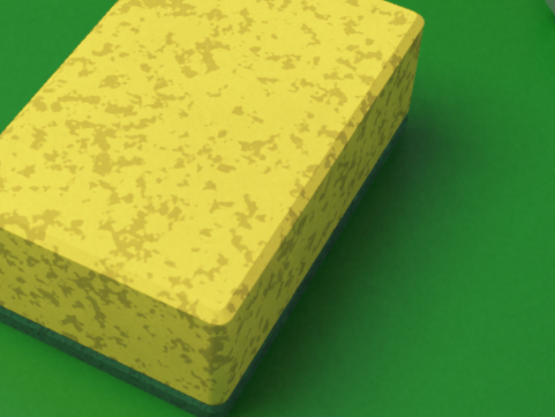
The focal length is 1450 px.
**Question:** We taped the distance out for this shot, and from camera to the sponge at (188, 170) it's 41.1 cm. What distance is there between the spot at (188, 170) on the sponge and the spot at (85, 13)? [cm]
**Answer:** 13.8 cm

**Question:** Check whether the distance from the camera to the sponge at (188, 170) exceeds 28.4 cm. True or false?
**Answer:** true

